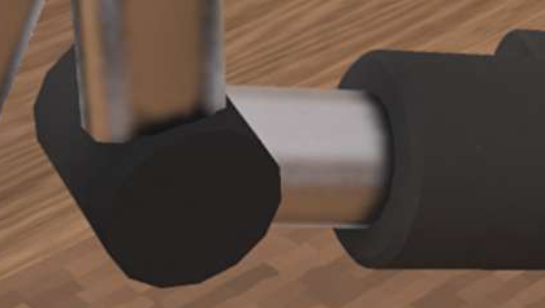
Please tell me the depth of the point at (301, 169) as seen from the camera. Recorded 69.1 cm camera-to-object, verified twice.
69.1 cm

